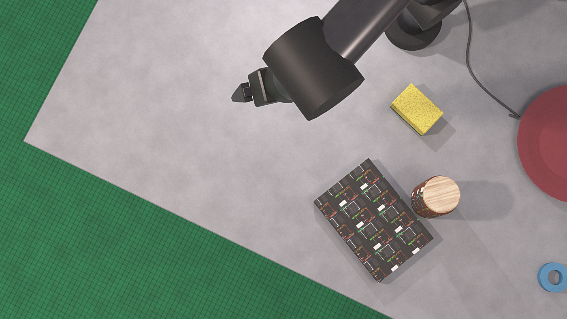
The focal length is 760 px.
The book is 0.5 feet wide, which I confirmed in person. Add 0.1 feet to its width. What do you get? 0.6 feet
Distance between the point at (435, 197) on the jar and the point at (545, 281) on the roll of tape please Approximately 1.1 feet
